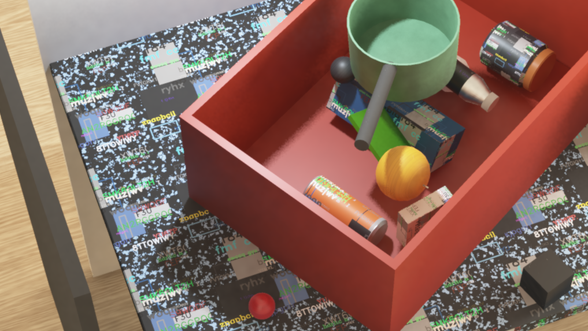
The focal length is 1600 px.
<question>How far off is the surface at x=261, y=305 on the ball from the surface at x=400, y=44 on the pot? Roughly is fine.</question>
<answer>47 centimeters</answer>
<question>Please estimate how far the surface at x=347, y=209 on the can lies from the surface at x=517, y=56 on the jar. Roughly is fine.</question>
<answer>39 centimeters</answer>
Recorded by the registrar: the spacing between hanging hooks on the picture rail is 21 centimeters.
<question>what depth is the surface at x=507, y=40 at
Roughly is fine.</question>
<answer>257 centimeters</answer>
